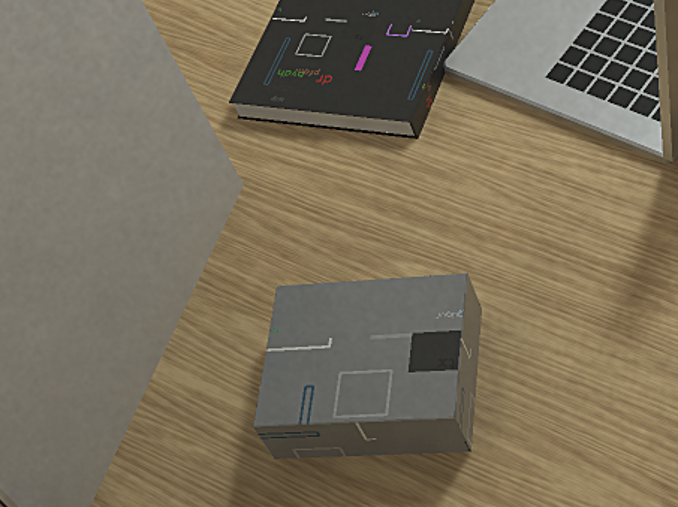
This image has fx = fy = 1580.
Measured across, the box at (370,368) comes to 144 mm.
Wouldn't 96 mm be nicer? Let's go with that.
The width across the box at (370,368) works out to 144 mm.
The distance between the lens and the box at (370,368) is 1049 mm.
